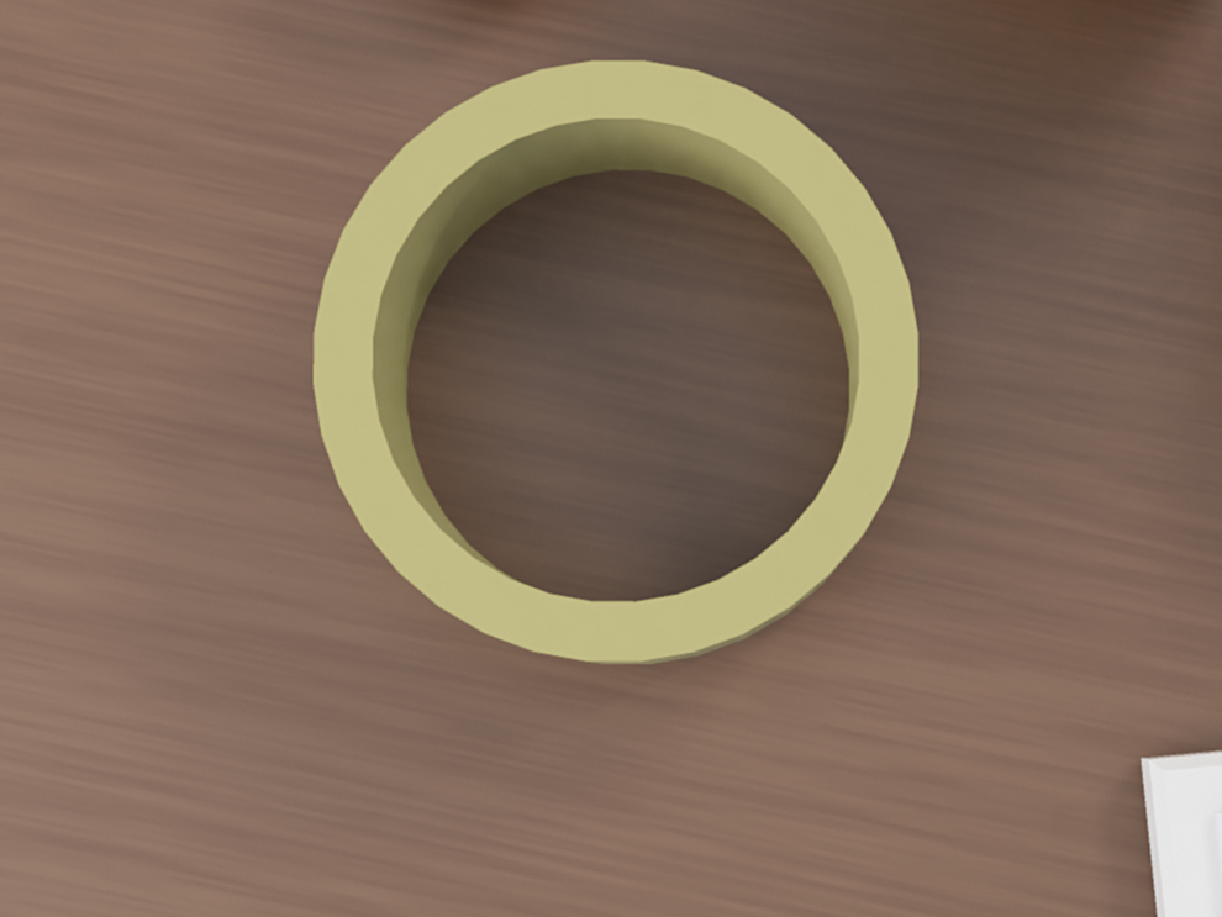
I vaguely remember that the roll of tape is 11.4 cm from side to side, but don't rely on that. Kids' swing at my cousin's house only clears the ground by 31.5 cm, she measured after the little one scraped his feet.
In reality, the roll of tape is 9.4 cm wide.
